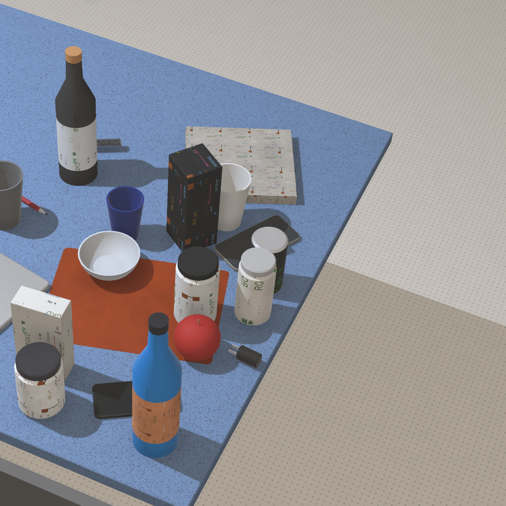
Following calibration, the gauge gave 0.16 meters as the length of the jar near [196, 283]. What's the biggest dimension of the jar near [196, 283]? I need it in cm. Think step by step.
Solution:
Physical span = 16.0 cm (your figure)
Answer: 16.0 cm
